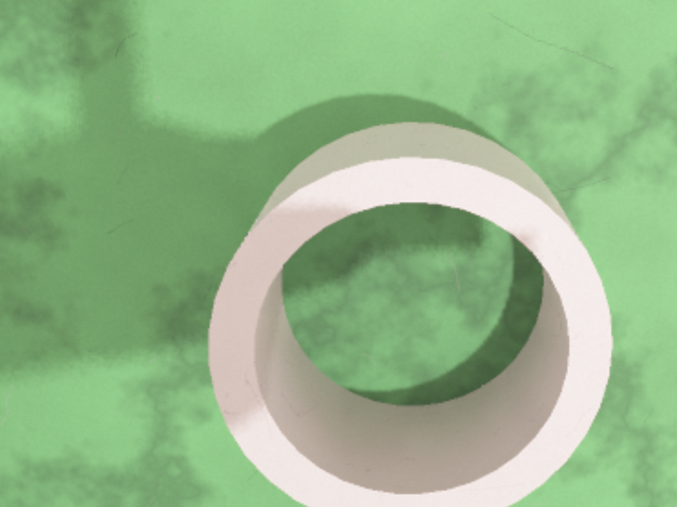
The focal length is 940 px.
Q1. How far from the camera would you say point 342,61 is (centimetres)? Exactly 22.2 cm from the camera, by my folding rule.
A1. 22.2 cm

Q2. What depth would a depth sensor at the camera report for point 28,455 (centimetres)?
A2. 25.9 cm

